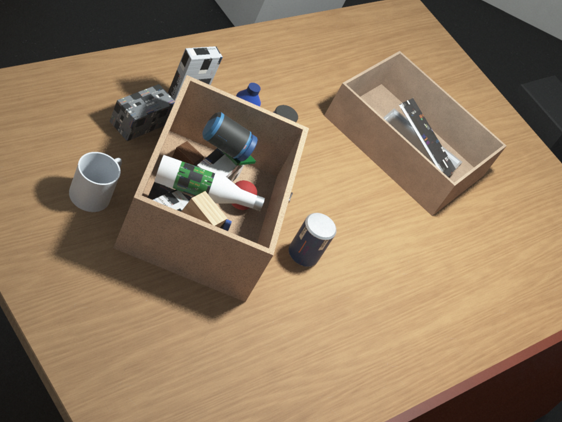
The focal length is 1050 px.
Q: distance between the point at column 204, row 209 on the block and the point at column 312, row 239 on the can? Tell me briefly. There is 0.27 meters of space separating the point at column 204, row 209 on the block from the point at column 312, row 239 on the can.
I get 0.27 meters.

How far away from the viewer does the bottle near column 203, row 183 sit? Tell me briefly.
Depth: 2.17 meters.

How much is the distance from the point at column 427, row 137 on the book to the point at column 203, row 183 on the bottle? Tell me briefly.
Straight line: 0.69 meters.

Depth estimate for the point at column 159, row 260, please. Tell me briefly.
That's 2.16 meters.

